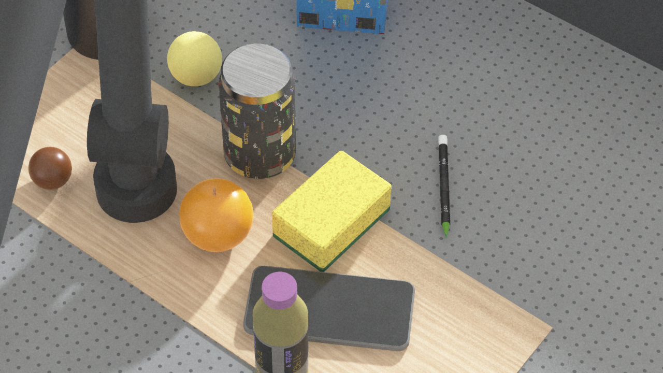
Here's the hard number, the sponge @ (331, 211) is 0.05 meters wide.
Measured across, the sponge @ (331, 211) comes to 0.05 meters.
